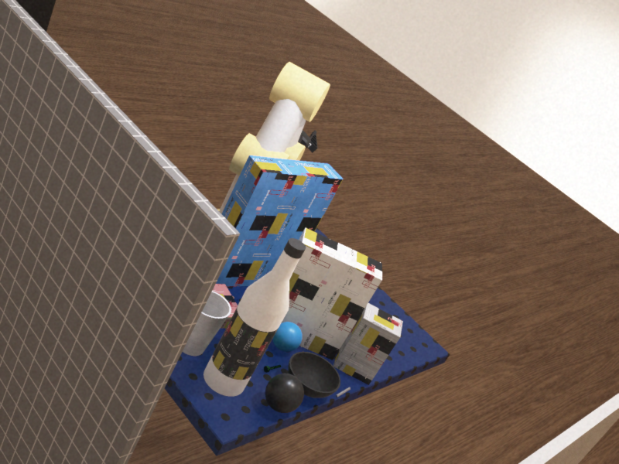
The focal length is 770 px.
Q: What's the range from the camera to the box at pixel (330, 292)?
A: That's 144.3cm.
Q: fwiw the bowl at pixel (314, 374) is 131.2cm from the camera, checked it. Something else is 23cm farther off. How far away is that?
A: Going by the figure you gave, it's 154.2cm.
